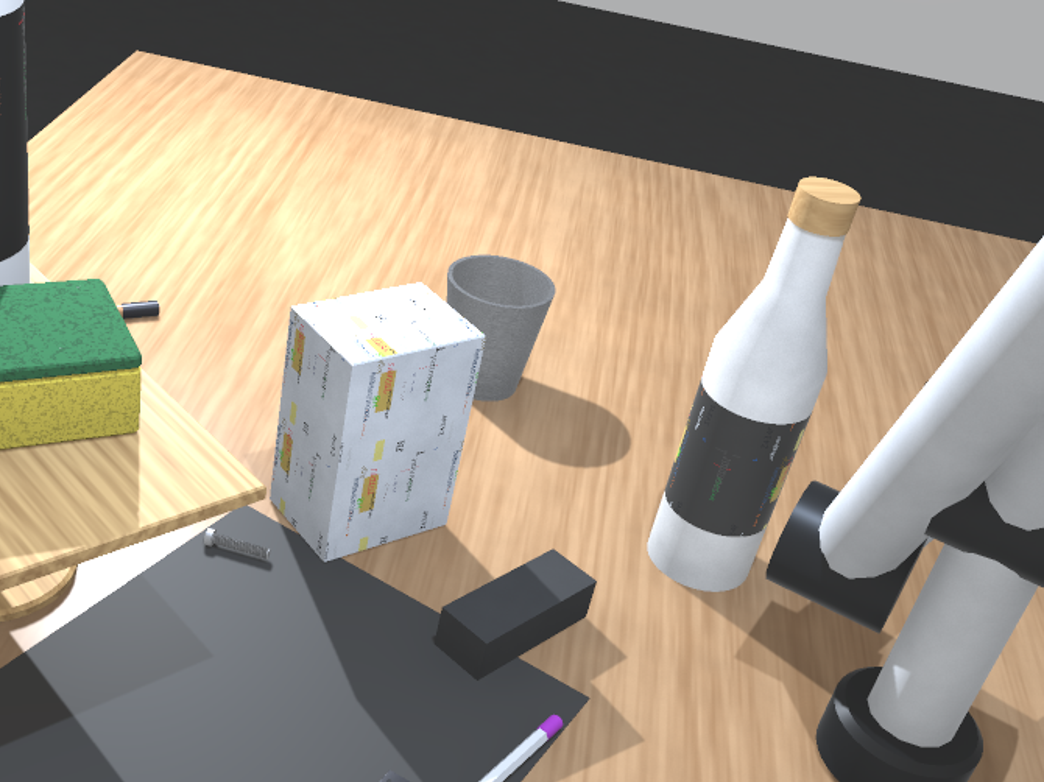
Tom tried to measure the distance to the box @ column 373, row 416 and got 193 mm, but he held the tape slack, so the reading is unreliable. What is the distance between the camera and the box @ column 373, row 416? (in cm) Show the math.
Real size: about 10.0 cm
Edges: (279, 411), (465, 432)
Apparent size = sqrt((465 - 279)^2 + (432 - 411)^2) = 187 px
Focal length: about 1310 px
Distance from the camera = focal length * real size / apparent size = 1310 * 10.0 / 187 = 70.1 cm
